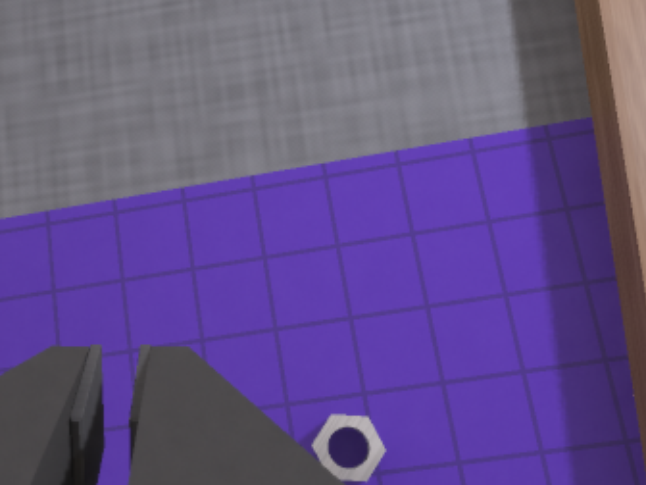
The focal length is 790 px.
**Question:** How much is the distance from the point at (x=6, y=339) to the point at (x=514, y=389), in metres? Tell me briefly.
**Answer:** Around 0.168 m.

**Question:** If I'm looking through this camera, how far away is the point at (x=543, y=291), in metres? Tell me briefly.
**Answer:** That's 0.266 m.

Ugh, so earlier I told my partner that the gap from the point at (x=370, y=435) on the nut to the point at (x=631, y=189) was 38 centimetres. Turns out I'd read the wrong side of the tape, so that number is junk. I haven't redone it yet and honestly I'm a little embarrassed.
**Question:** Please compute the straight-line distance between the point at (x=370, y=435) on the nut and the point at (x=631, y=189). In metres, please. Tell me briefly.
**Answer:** About 0.107 m, straight-line.

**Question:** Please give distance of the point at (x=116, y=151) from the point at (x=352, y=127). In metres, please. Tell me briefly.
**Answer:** 0.084 m

